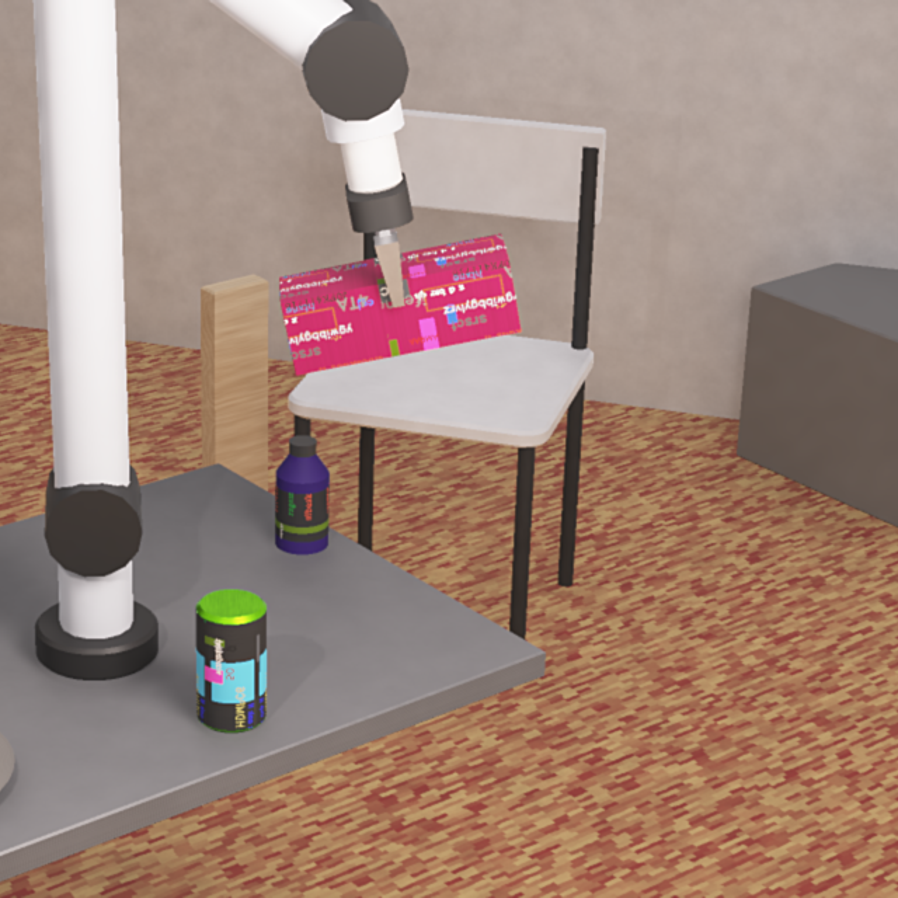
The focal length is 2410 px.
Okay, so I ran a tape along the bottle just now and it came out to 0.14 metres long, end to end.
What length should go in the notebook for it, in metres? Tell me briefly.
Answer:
It's 0.14 metres long.
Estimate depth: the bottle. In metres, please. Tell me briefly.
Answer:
That's 2.78 metres.
